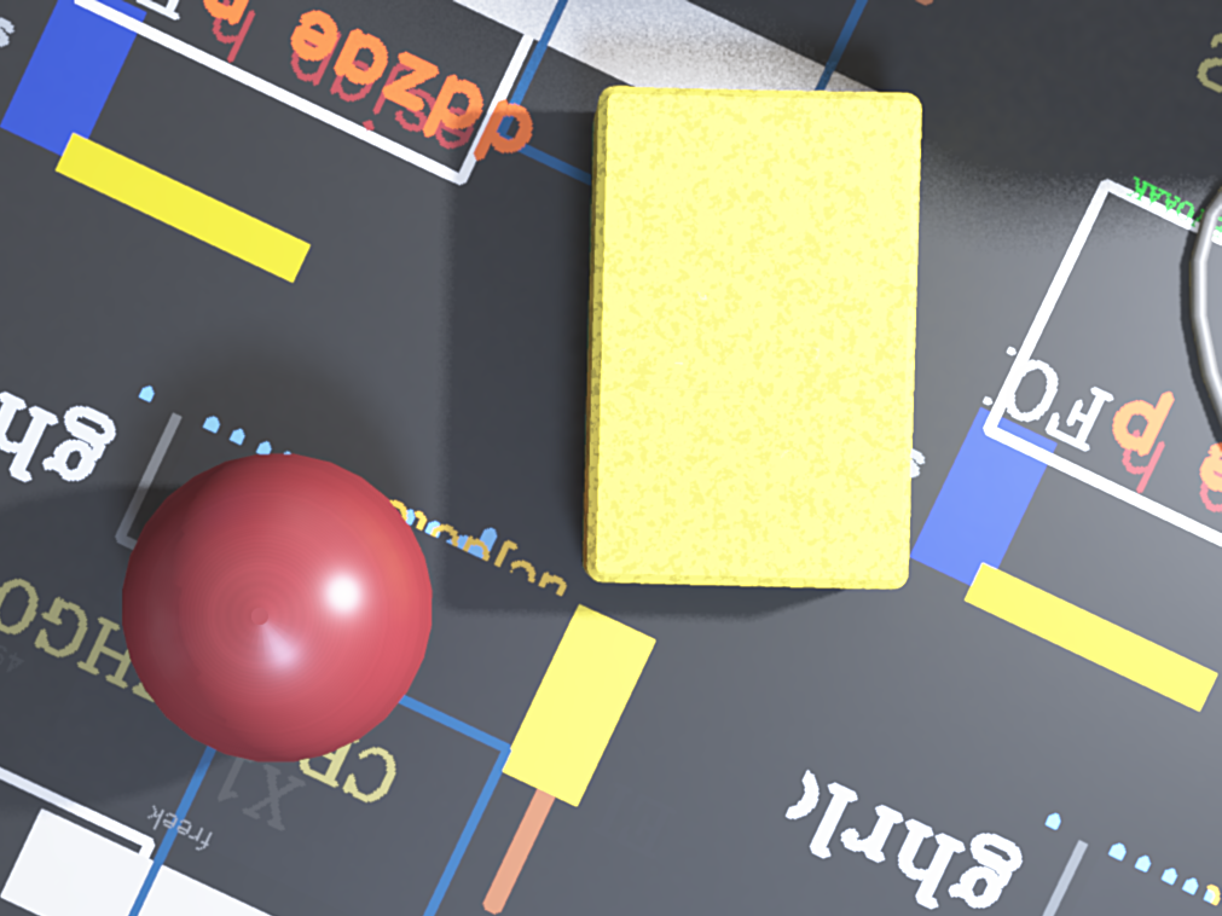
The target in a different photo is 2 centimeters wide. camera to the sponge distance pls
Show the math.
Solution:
Actual size: about 7.1 cm
Edges: (588, 333), (913, 341)
Size in the image = sqrt((913 - 588)^2 + (341 - 333)^2) = 325 px
Focal length: about 1970 px
Depth = focal length * actual size / size in the image = 1970 * 7.1 / 325 = 43.0 cm
